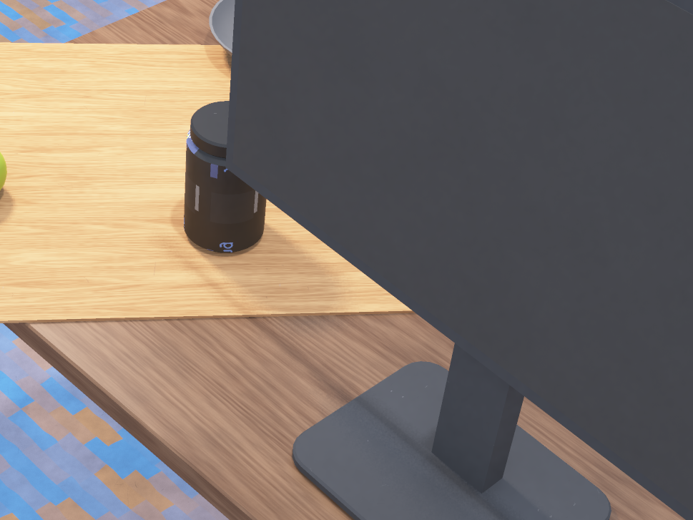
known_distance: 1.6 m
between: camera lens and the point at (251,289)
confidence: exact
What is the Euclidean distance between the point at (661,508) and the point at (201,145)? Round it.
It comes to 0.62 m.
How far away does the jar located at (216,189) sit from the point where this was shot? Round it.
Depth: 1.57 m.
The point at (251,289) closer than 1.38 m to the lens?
No
